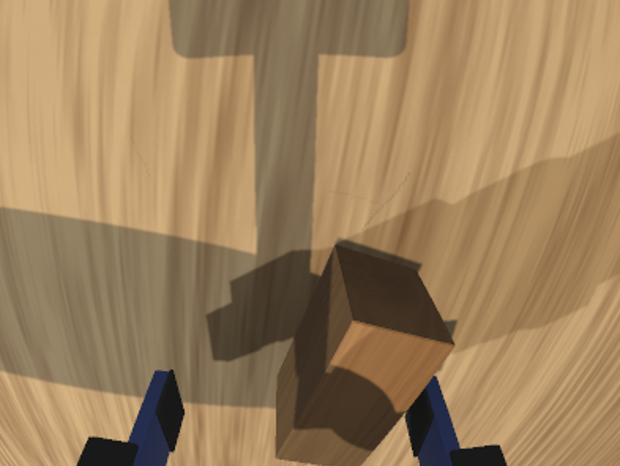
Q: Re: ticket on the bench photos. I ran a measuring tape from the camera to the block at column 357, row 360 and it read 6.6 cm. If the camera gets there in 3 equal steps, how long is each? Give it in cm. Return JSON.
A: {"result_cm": 2.2}
